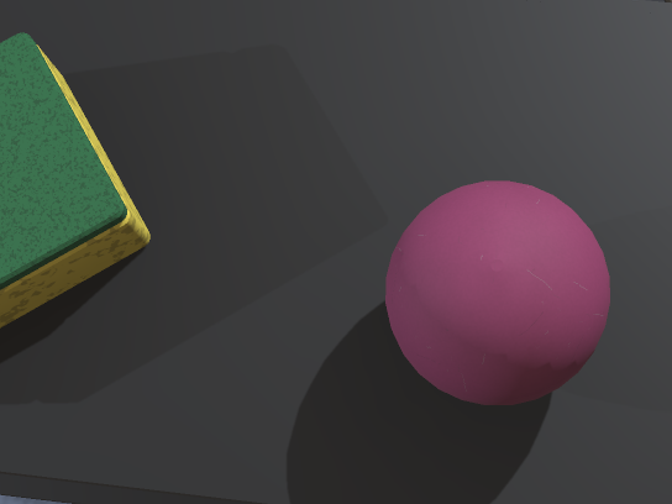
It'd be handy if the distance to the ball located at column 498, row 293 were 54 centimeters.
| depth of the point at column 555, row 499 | 39.1 centimeters. |
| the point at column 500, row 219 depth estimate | 35.4 centimeters. |
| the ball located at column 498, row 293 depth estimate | 34.7 centimeters. |
